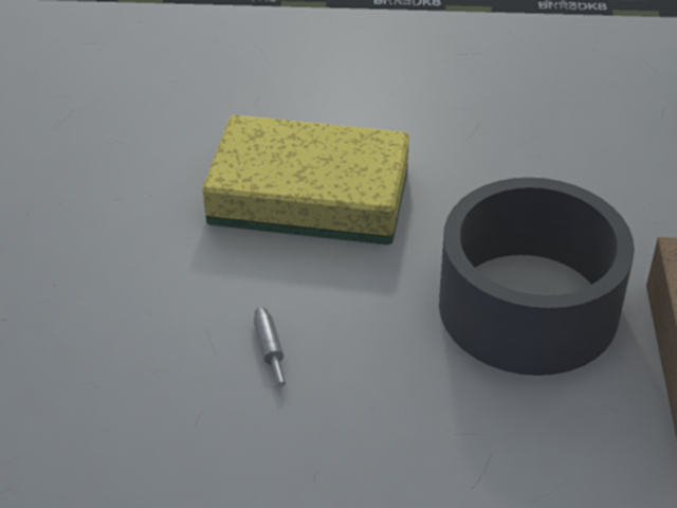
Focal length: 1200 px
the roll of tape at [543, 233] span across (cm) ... 8.8
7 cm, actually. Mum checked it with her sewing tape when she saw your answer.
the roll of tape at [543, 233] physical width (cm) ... 7
